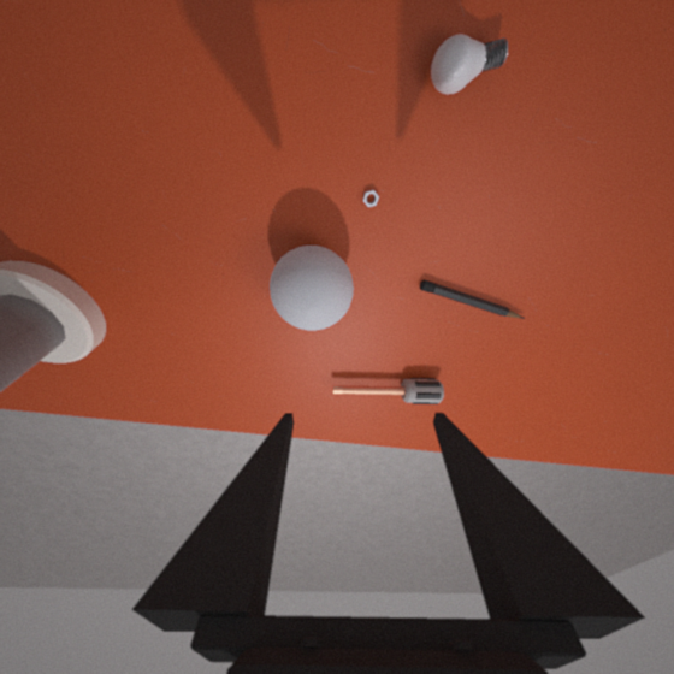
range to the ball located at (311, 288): 17.6 cm
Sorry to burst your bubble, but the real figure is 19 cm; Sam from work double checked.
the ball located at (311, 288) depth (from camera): 19 cm
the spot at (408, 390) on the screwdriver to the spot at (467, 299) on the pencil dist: 11.5 cm
